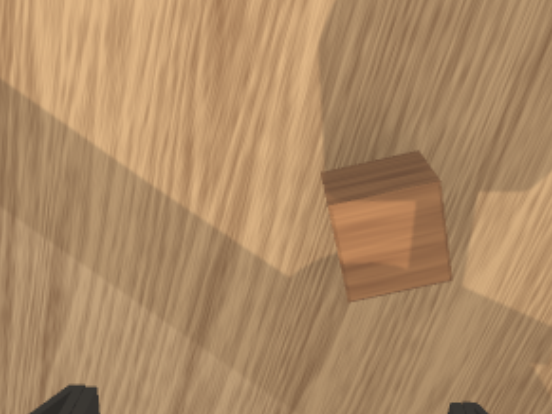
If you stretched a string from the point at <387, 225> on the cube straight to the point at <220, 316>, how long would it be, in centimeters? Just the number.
9.4
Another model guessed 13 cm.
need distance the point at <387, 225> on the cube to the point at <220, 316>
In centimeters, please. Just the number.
9.4
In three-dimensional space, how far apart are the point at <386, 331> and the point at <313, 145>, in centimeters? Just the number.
9.1
